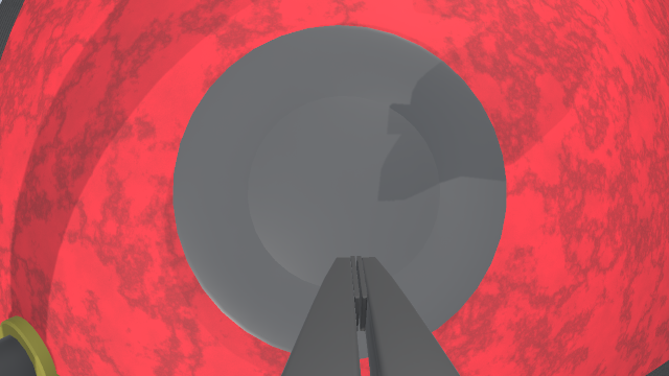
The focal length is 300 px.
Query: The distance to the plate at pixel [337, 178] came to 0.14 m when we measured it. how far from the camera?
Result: 0.14 m
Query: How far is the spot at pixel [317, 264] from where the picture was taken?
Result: ~0.139 m
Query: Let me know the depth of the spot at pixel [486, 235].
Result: ~0.136 m
